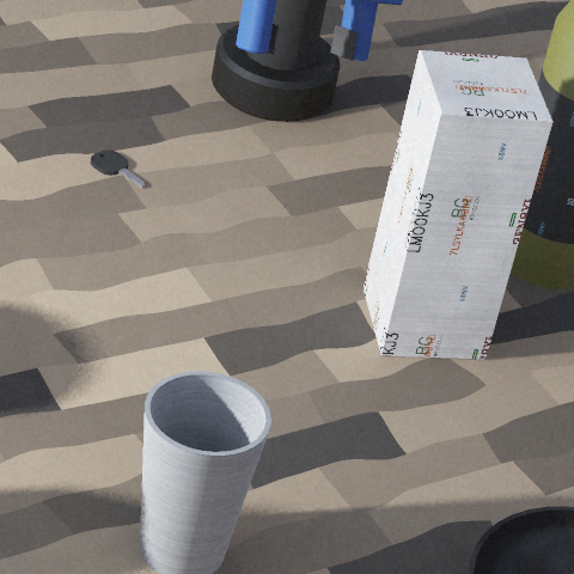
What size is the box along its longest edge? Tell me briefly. around 20 cm
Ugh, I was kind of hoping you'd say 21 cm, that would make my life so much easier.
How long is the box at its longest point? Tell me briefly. I'd say 20 cm.
